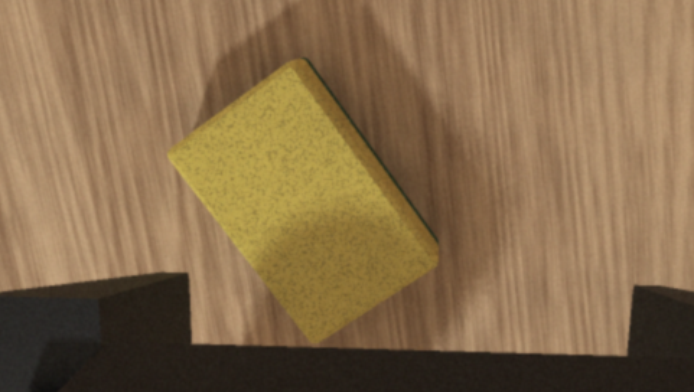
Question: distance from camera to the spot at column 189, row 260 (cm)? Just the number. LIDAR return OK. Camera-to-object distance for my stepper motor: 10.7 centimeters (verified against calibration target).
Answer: 32.5

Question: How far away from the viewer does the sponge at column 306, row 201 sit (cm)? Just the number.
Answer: 28.5

